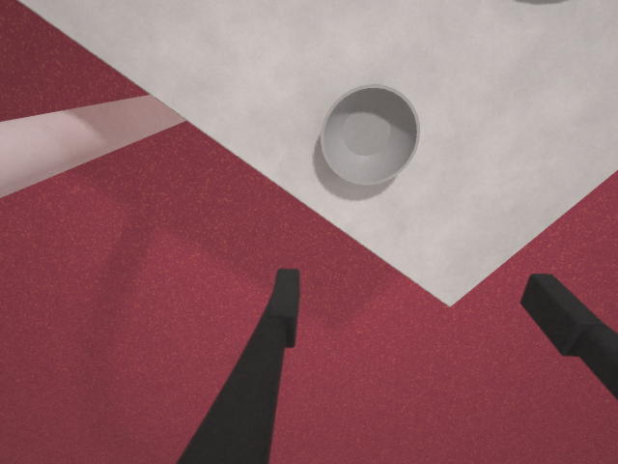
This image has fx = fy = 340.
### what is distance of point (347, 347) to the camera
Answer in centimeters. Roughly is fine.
163 cm

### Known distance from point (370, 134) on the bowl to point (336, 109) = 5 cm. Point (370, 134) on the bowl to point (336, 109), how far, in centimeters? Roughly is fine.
5 cm

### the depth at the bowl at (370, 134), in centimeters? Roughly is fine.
36 cm

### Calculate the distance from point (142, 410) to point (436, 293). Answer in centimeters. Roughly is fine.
216 cm

